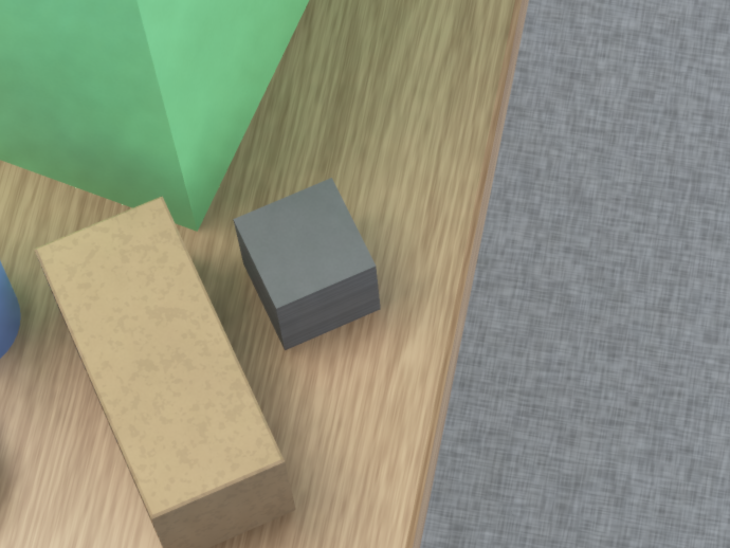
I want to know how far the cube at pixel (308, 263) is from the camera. Around 74.9 cm.
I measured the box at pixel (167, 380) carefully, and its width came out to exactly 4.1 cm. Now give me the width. 4.1 cm.
